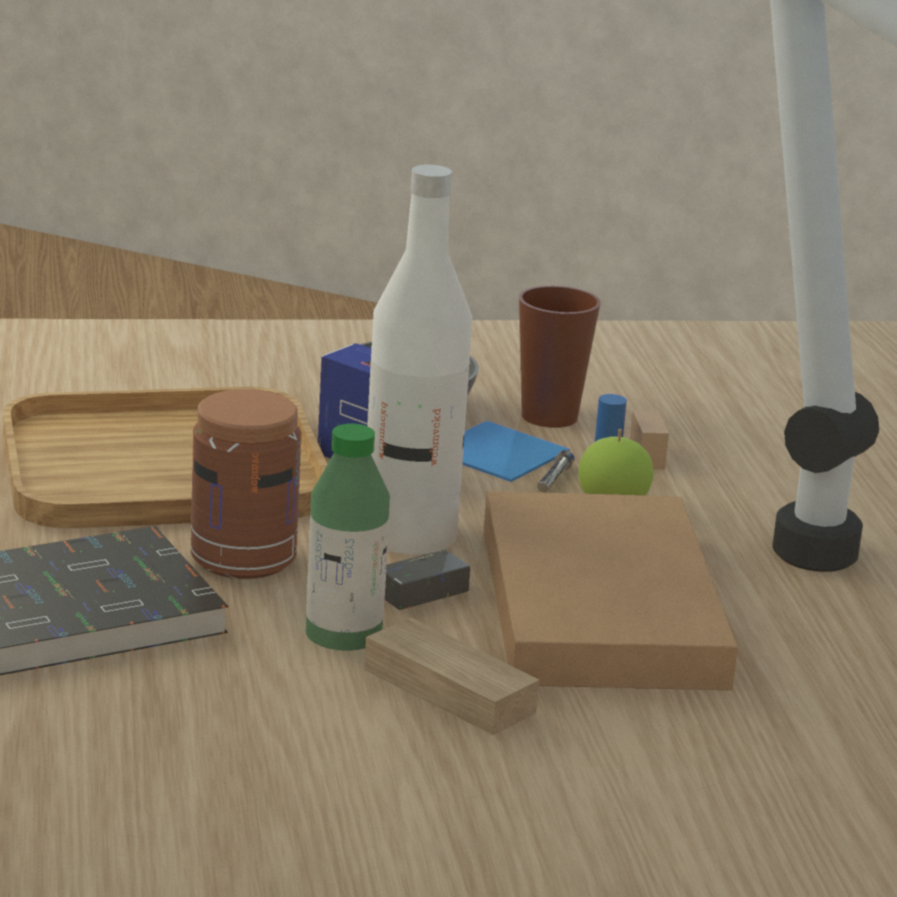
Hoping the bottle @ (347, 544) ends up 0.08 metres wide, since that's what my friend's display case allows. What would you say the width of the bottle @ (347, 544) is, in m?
Around 0.05 metres across.
